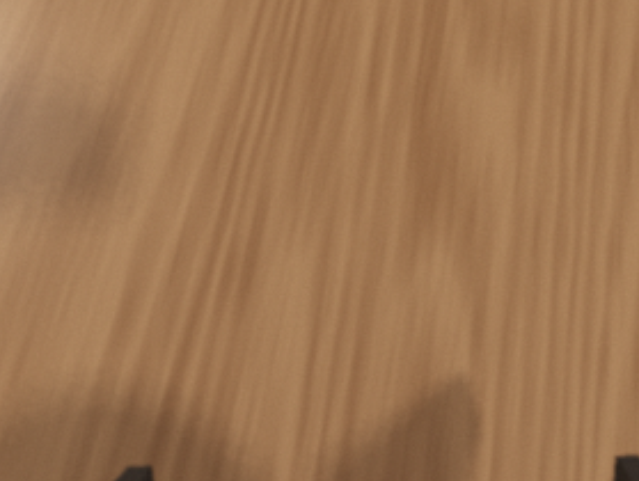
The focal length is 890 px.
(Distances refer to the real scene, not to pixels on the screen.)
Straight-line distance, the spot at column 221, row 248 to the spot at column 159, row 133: 0.034 meters.
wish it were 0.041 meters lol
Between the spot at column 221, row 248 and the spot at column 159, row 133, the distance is 0.034 meters.
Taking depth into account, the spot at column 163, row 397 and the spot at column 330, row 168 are 0.072 meters apart.
